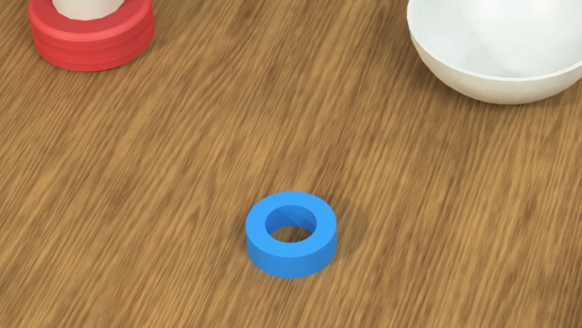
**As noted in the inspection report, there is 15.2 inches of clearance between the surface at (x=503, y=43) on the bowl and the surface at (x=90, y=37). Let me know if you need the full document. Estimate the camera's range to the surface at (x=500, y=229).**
49.5 inches

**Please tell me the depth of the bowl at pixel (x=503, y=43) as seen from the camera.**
55.9 inches

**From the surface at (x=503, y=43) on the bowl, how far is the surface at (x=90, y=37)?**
15.2 inches

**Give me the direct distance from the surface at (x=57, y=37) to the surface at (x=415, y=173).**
14 inches

